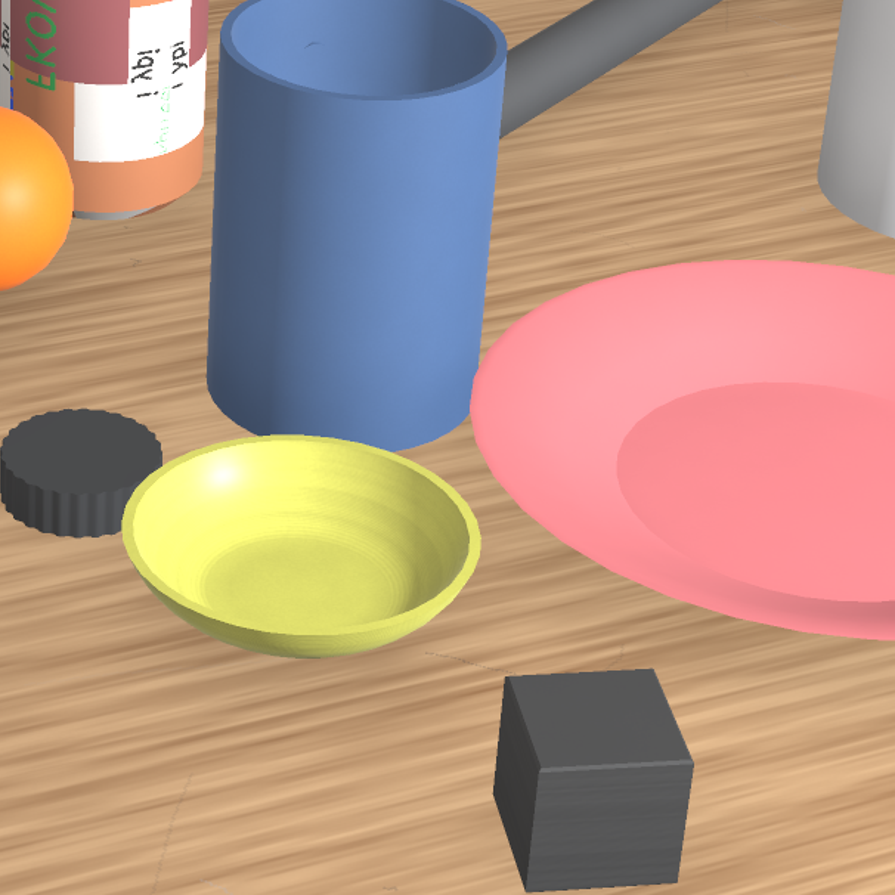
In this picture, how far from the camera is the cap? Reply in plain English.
Depth: 82.7 cm.
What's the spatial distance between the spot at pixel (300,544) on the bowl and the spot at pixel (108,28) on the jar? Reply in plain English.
approx 20.5 cm
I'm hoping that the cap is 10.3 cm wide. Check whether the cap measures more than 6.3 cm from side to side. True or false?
False.
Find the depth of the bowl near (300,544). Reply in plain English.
Looks like 81.9 cm.
